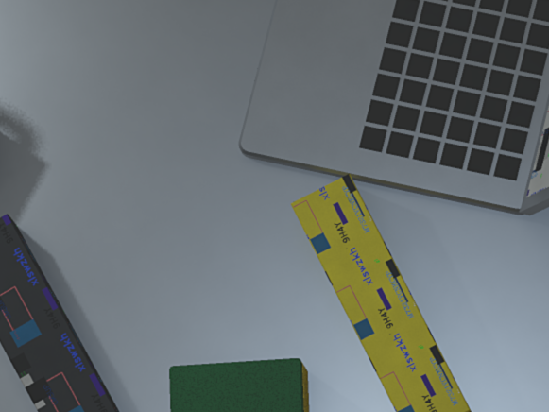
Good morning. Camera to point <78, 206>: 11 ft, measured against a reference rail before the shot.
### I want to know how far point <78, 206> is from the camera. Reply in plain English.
Measured from the camera, point <78, 206> is 11 ft away.

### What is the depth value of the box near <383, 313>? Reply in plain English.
The depth of the box near <383, 313> is 11 ft.

